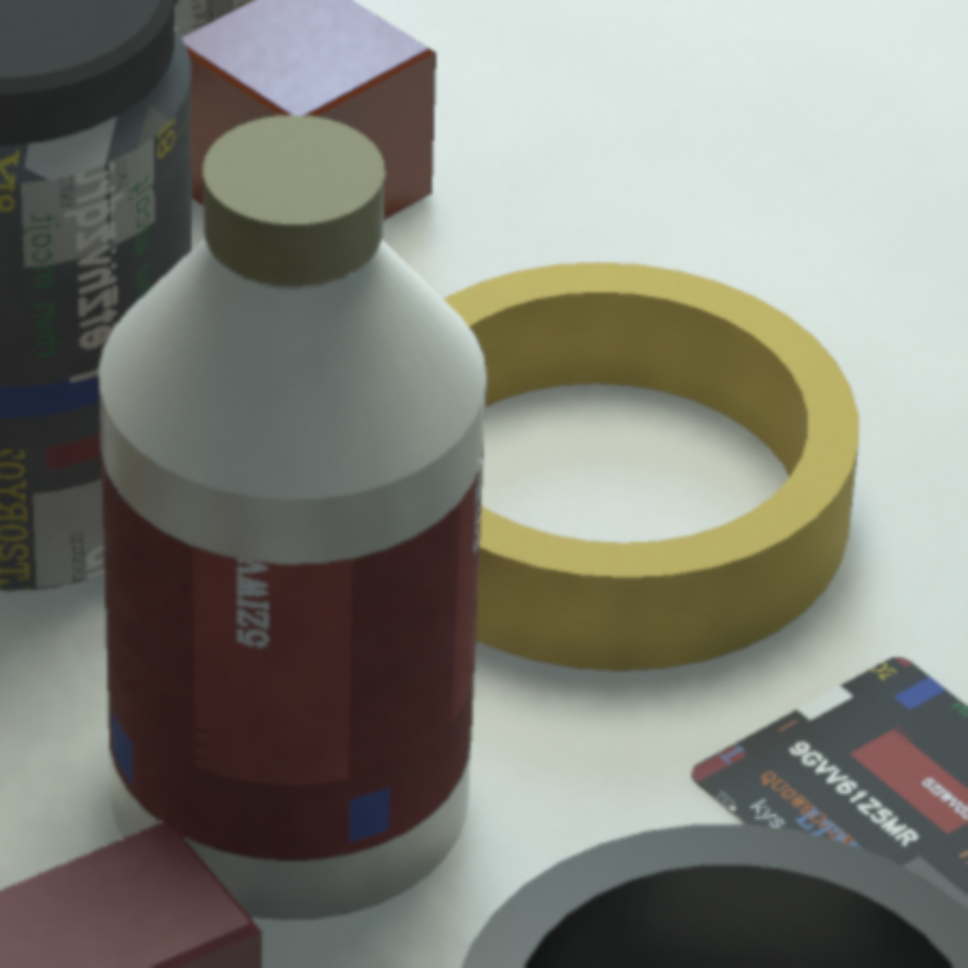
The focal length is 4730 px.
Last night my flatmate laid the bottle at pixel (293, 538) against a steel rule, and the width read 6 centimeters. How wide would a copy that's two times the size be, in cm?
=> Going by the figure you gave, it's 12 centimeters.
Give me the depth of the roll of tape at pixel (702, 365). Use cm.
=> 88 centimeters.
